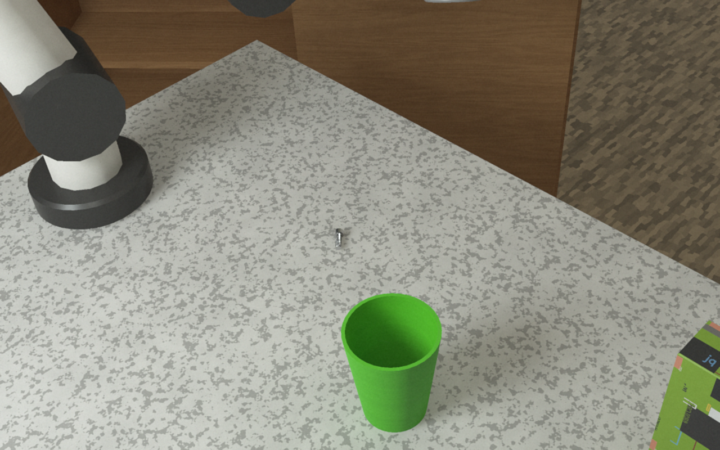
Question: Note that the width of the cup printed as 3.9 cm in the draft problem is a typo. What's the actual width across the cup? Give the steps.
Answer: Distance from the camera ≈ 66.7 cm
Opposite edges: (352, 374), (438, 348)
Apparent span = √((438 − 352)² + (374 − 348)²) = 90 px
Focal length ≈ 880 px
True span = distance from the camera × apparent span / focal length = 66.7 × 90 / 880 = 6.8 cm
